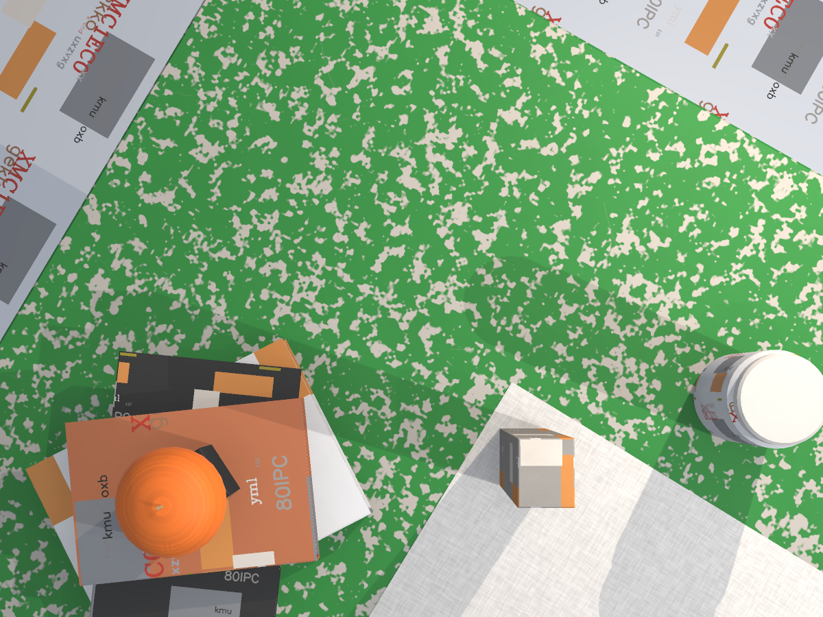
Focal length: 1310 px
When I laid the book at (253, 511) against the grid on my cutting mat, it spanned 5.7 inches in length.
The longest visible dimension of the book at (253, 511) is 5.7 inches.
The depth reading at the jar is 28.8 inches.
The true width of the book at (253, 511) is 3.8 inches.
